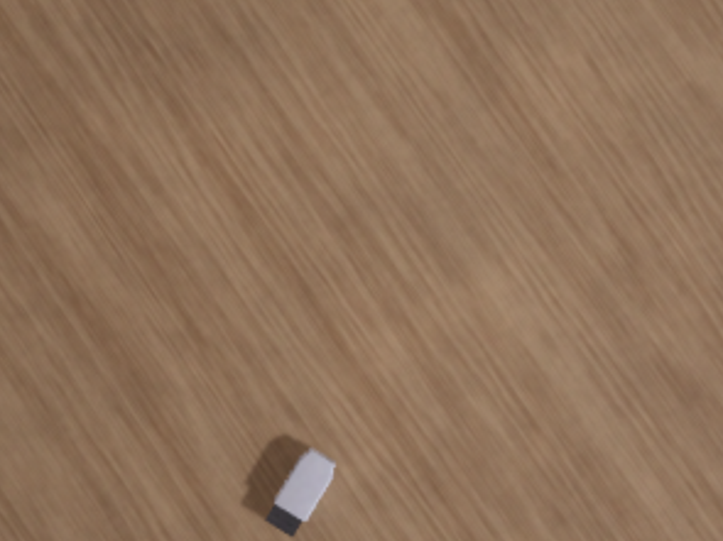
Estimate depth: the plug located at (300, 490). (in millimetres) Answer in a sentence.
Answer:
The plug located at (300, 490) has a depth from the camera of 305 millimeters.
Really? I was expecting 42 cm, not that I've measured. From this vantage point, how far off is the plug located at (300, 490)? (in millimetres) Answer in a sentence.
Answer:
The distance between the lens and the plug located at (300, 490) is 305 millimeters.
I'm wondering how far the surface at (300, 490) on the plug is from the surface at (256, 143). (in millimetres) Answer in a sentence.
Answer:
The segment joining the surface at (300, 490) on the plug and the surface at (256, 143) has a length of 152 millimeters.
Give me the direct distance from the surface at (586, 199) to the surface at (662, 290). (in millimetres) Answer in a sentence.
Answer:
From the surface at (586, 199) to the surface at (662, 290) it is 52 millimeters.
